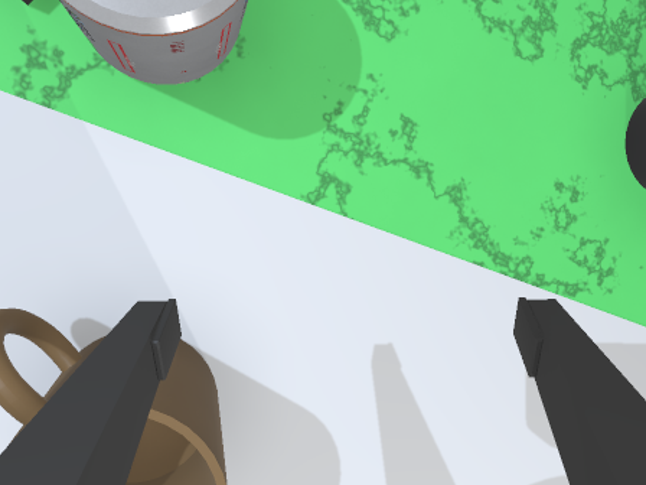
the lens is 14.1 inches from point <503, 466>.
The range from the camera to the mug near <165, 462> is 12.5 inches.
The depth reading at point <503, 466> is 14.1 inches.
